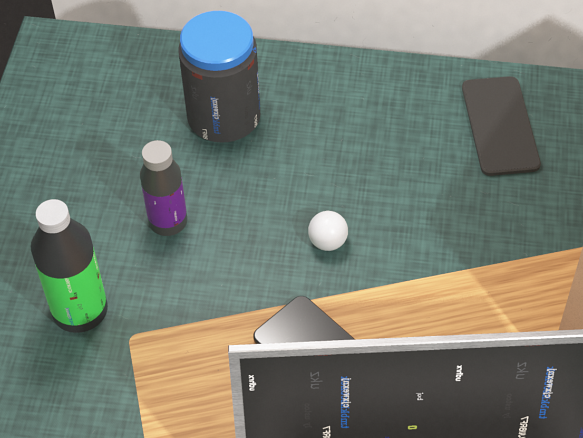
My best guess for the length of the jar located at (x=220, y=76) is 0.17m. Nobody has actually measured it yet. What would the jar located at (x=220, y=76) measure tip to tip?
0.15m
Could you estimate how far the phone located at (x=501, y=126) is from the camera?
1.48m
